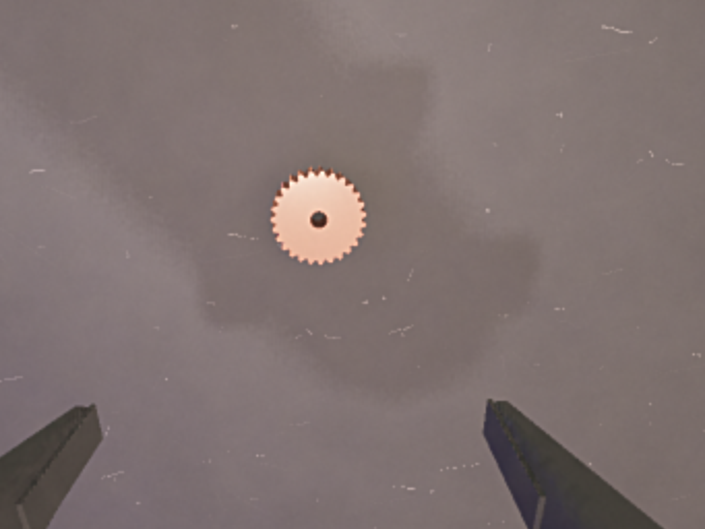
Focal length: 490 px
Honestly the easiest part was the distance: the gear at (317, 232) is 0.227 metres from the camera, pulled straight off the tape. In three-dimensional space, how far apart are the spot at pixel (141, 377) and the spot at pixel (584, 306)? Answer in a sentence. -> The direct distance between the spot at pixel (141, 377) and the spot at pixel (584, 306) works out to 0.248 metres.
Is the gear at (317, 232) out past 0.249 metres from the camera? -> Nope
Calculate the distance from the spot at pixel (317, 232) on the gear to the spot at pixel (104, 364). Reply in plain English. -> Straight-line distance, the spot at pixel (317, 232) on the gear to the spot at pixel (104, 364): 0.138 metres.
